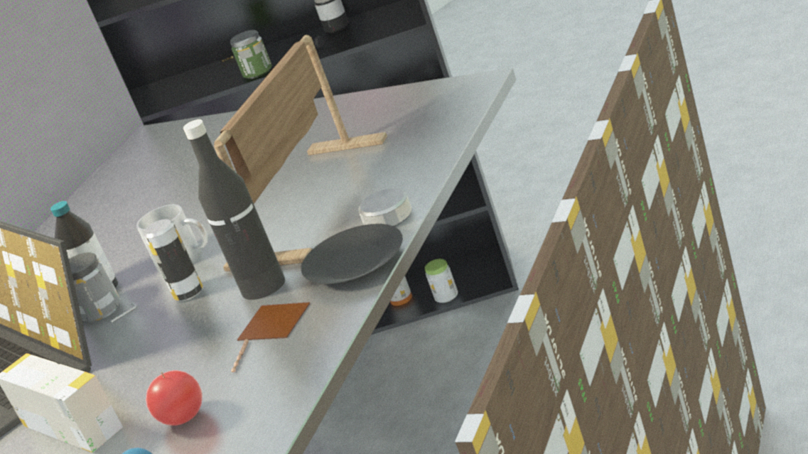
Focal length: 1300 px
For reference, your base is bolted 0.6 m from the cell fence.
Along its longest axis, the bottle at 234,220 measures 0.3 m.
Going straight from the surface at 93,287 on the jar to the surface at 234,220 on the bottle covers 0.3 m.
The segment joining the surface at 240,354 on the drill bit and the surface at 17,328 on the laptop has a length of 0.5 m.
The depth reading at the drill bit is 1.9 m.
